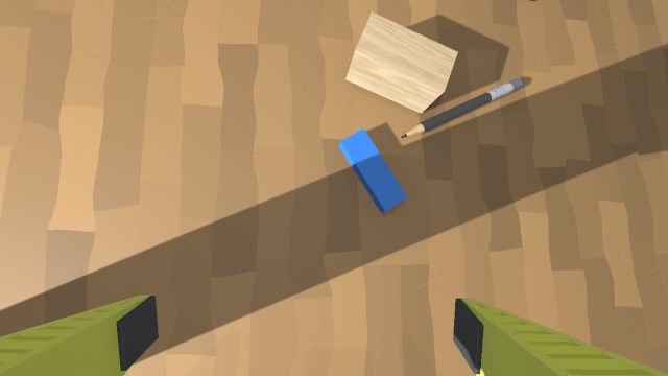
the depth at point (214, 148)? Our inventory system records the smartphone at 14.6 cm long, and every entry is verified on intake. The depth of point (214, 148) is 21.5 cm.
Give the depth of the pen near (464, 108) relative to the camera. The range from the camera to the pen near (464, 108) is 23.9 cm.
